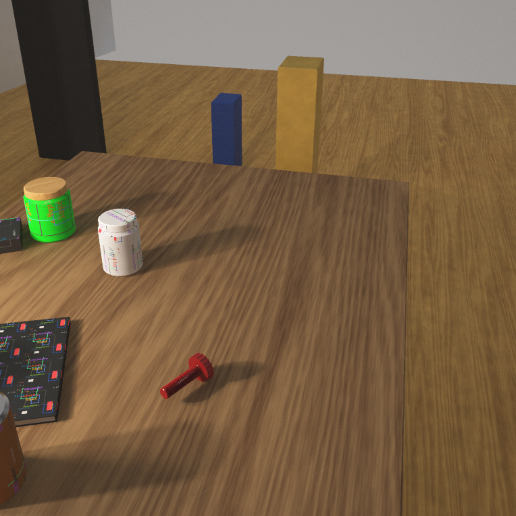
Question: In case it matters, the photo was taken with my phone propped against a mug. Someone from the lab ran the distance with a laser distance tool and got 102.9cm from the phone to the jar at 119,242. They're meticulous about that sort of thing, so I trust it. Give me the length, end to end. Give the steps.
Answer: Distance from the camera = 102.9 cm (as stated)
Endpoints: (116, 208), (124, 275)
Apparent size = √((124 − 116)² + (275 − 208)²) = 67 px
Focal length ≈ 600 px
Actual size = distance from the camera × apparent size ÷ focal length = 102.9 × 67 ÷ 600 = 11.5 cm
